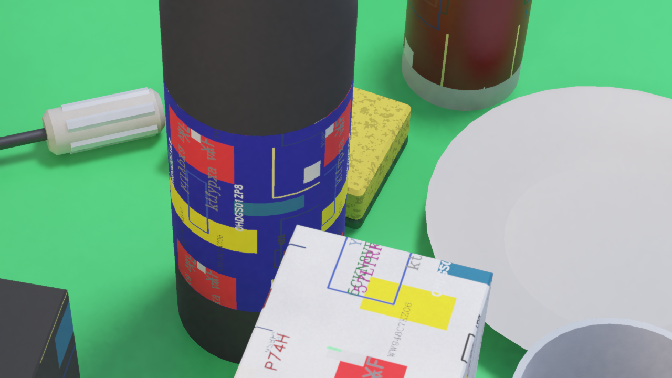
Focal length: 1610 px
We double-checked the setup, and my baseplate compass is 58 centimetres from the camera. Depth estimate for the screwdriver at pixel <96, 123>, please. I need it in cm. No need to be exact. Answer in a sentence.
Relative to the camera, the screwdriver at pixel <96, 123> sits at a depth of 79 centimetres.

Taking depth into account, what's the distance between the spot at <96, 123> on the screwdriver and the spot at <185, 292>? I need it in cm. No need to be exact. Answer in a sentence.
From the spot at <96, 123> on the screwdriver to the spot at <185, 292> it is 12 centimetres.

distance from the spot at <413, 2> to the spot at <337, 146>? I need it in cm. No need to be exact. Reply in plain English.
Straight-line distance, the spot at <413, 2> to the spot at <337, 146>: 19 centimetres.

